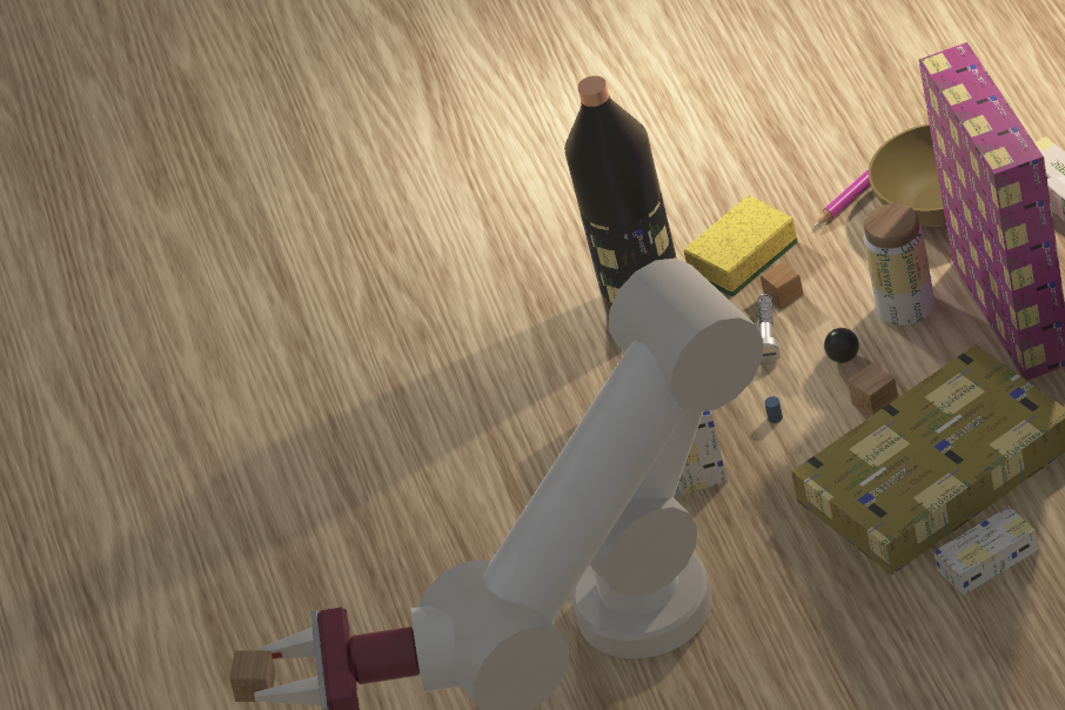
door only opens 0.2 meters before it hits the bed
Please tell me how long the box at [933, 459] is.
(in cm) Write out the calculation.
Depth ≈ 389.0 cm
Endpoints: (833, 528), (1034, 386)
Size in pixels = √((1034 − 833)² + (528 − 386)²) = 246 px
Focal length ≈ 3880 px
Real size = depth × size in pixels / focal length = 389.0 × 246 / 3880 = 24.7 cm
